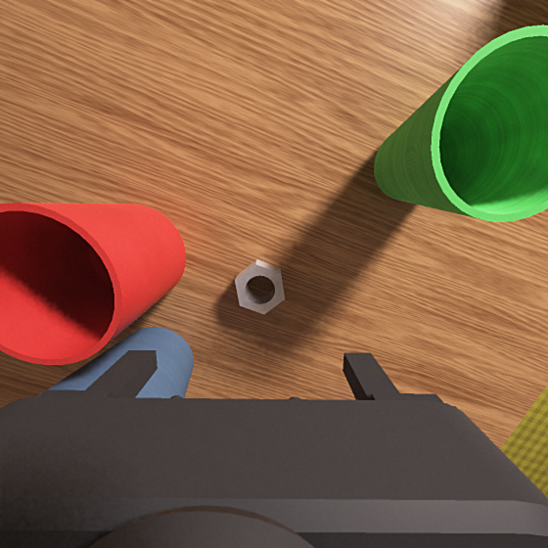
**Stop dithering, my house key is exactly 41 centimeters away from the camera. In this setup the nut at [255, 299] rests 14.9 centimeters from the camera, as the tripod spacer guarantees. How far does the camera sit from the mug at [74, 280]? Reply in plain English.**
The camera is separated from the mug at [74, 280] by 13.2 centimeters.

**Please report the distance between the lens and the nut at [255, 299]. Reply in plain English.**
The z-distance from the camera to the nut at [255, 299] is 14.9 centimeters.

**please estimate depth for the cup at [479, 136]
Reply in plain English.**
The cup at [479, 136] is at a depth of 11.2 centimeters.

